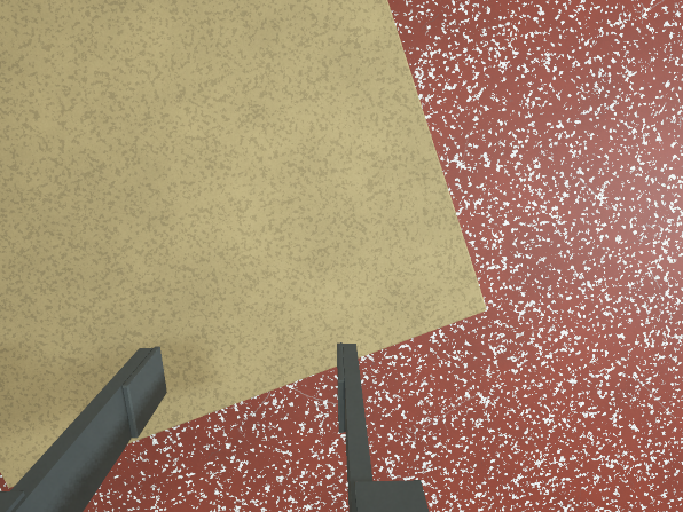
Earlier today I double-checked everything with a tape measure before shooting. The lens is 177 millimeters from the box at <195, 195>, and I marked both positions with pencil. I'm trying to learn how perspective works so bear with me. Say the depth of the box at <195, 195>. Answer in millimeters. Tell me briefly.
The camera is 177 millimeters from the box at <195, 195>.
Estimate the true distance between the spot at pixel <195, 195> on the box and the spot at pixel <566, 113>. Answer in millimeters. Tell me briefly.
Straight line: 208 millimeters.
